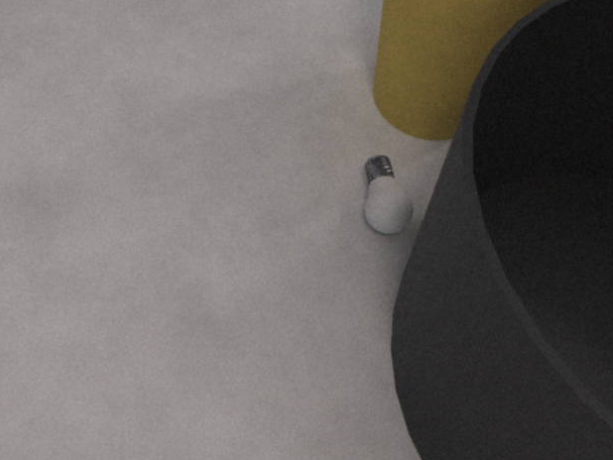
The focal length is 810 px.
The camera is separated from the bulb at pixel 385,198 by 33.3 cm.
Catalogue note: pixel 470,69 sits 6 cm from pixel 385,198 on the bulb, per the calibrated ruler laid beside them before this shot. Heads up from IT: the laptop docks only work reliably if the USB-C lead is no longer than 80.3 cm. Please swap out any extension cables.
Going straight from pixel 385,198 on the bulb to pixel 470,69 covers 6 cm.
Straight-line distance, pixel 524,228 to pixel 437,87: 6.8 cm.
